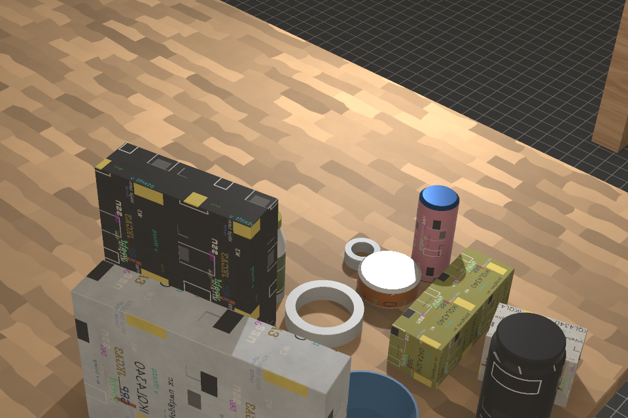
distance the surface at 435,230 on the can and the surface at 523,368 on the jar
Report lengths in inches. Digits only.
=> 11.3
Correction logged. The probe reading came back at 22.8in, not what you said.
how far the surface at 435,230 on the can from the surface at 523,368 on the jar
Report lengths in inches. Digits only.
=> 22.8
